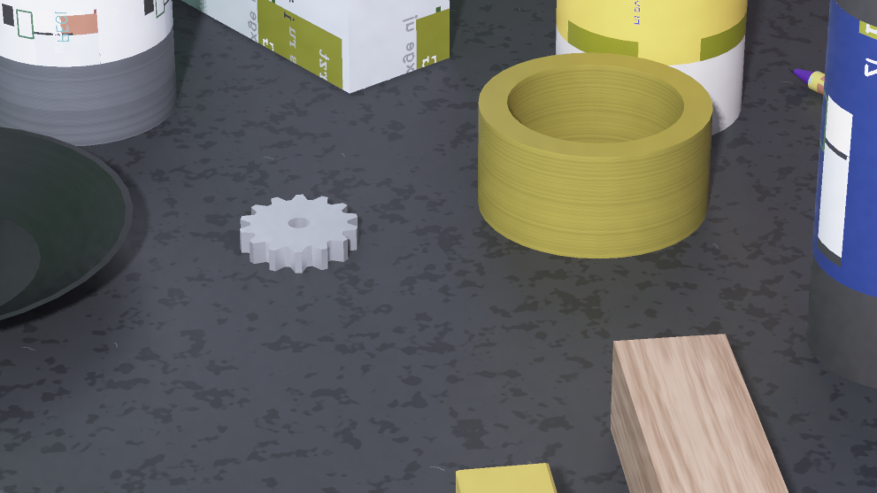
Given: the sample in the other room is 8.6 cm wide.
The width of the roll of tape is 9.8 cm.
